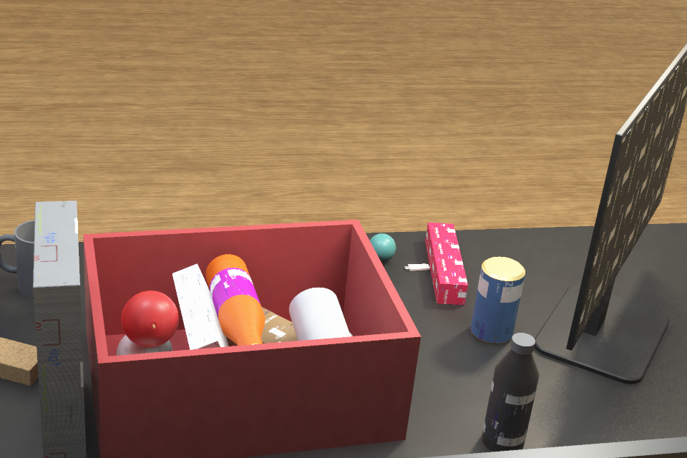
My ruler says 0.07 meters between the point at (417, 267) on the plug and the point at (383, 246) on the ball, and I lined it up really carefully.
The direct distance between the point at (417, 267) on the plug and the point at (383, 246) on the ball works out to 0.07 meters.
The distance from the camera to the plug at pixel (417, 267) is 1.9 meters.
